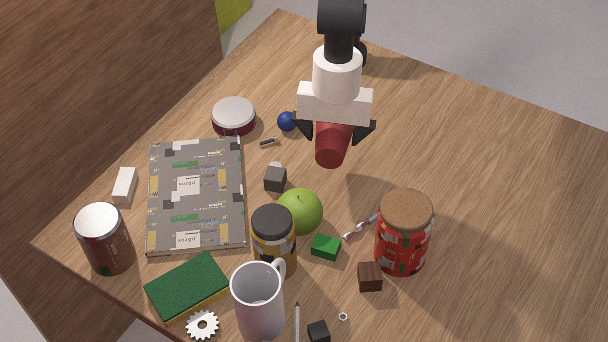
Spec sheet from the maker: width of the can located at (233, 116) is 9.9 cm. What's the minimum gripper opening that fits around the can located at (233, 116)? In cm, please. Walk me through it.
Real span = 9.9 cm (as stated)
No estimate is needed, so the answer is 9.9 cm.
